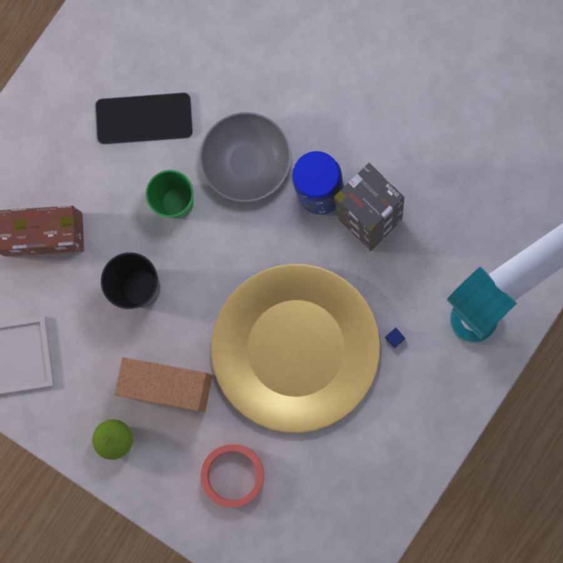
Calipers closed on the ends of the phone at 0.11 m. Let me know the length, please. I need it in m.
0.11 m
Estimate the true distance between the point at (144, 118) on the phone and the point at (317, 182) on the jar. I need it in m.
0.25 m
